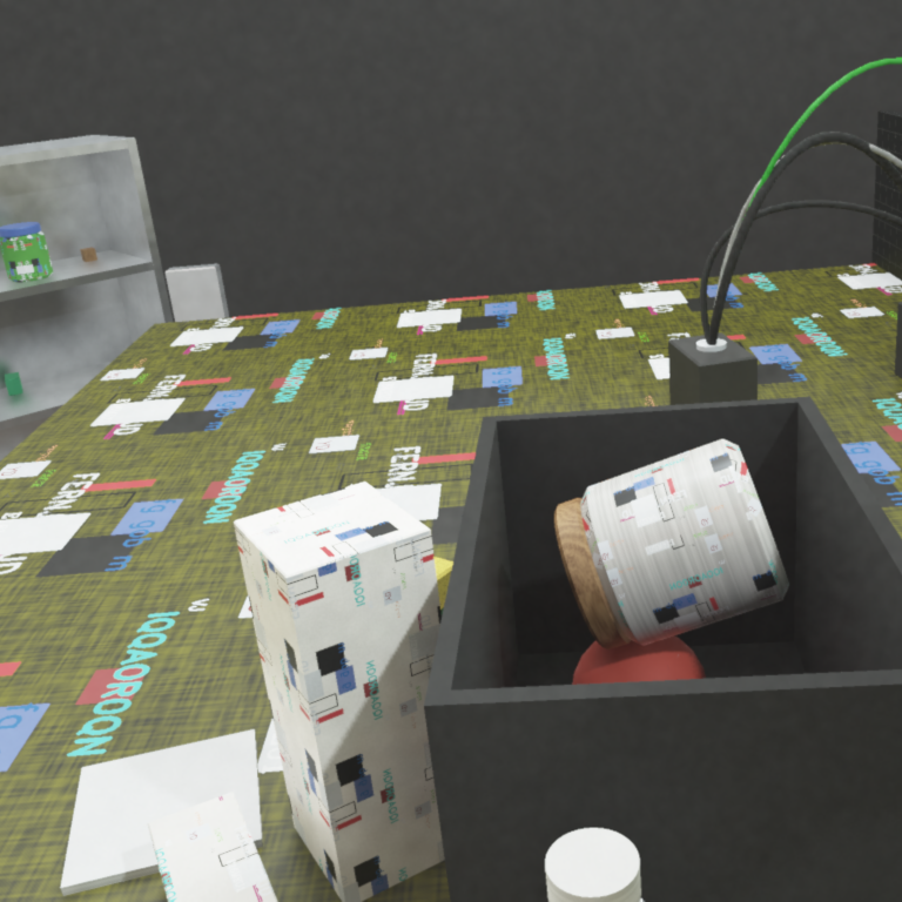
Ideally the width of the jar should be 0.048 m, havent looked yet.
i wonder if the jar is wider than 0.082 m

Yes.

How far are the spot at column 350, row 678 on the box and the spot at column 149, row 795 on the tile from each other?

Roughly 0.202 m.

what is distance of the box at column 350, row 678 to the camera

Roughly 0.487 m.

